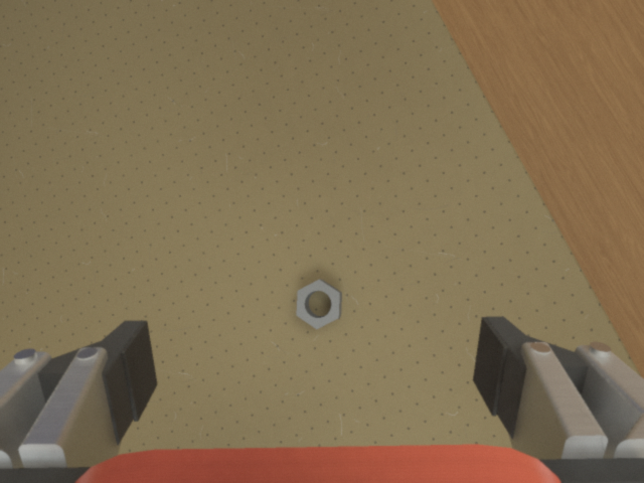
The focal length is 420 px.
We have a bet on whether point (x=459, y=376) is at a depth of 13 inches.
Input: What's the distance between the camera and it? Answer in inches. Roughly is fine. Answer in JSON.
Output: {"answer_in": 12}
